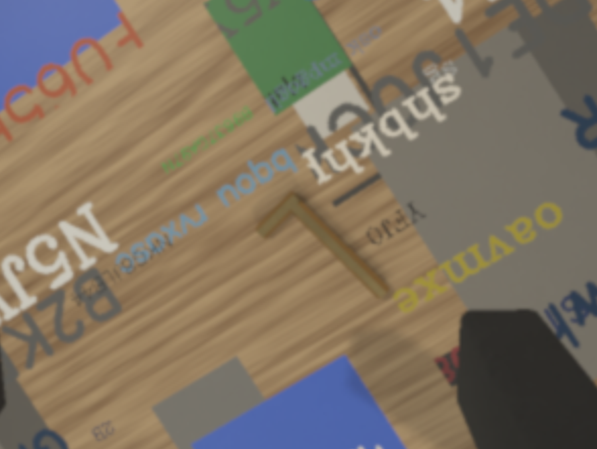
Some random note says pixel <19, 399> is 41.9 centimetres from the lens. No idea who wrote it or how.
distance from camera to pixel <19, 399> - 22.2 centimetres.
